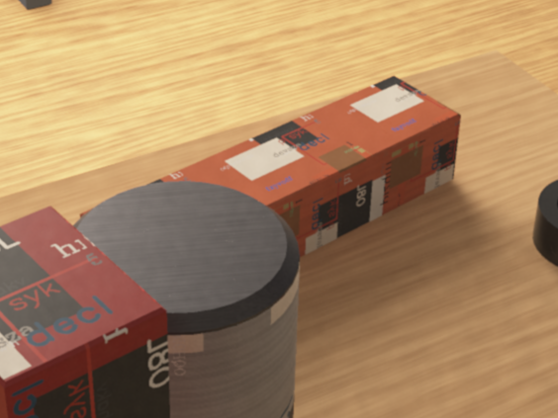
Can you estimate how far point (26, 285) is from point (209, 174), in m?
0.297
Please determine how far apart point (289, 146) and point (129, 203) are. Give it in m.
0.169
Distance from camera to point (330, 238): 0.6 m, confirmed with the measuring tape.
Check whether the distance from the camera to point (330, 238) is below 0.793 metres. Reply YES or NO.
YES.
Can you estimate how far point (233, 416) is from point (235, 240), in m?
0.054
